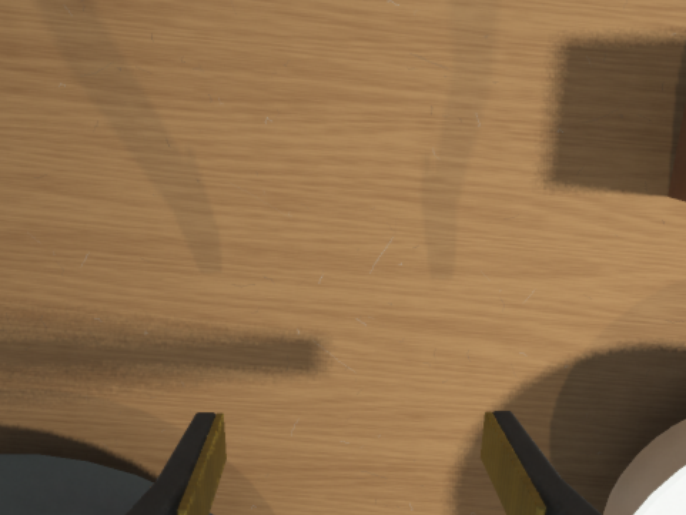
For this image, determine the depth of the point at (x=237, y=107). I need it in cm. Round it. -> ~16 cm
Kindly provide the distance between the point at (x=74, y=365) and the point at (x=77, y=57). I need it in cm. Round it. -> ~12 cm
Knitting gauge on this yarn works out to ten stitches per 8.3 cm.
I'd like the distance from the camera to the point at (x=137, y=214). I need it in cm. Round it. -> ~17 cm
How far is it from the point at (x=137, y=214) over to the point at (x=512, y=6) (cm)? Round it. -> ~14 cm
